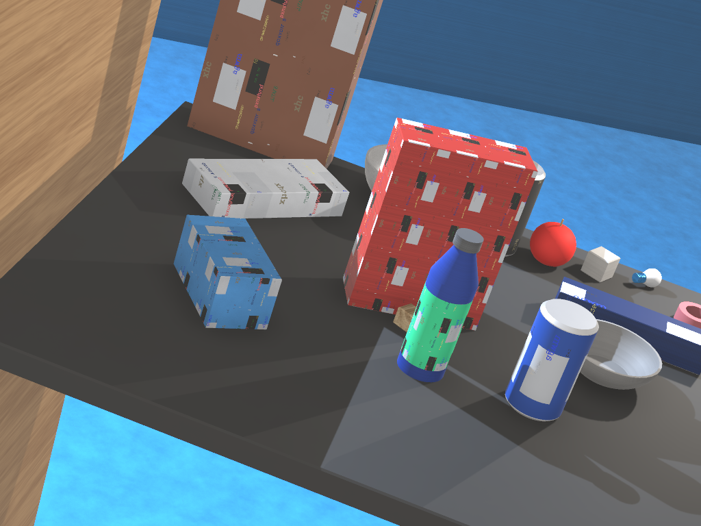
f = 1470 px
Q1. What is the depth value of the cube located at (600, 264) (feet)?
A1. 6.3 ft

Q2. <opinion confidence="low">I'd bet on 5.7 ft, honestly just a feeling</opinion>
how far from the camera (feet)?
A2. 6.3 ft

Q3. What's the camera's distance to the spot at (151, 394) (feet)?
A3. 4.7 ft

